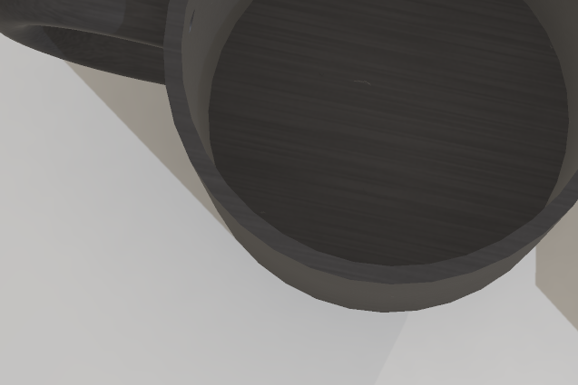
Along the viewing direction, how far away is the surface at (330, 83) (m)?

0.468 metres

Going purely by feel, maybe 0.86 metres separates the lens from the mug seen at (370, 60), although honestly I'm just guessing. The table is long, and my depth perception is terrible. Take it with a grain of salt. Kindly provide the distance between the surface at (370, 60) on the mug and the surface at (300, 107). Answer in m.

0.017 metres

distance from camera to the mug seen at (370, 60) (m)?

0.468 metres

